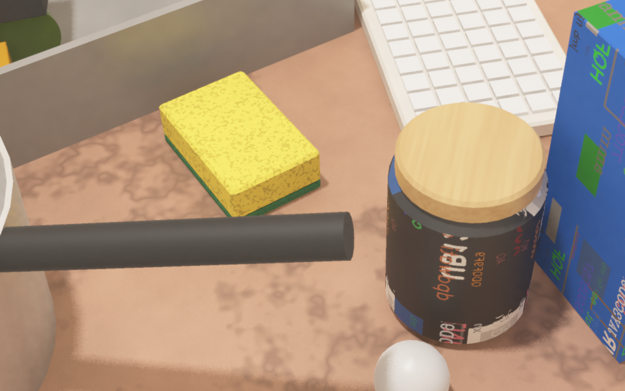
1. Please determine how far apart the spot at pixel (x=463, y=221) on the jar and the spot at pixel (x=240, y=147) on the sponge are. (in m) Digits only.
0.192
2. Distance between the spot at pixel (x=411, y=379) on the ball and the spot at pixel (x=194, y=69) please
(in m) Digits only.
0.295
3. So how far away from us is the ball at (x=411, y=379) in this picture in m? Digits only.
0.526
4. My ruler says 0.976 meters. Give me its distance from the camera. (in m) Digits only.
0.976
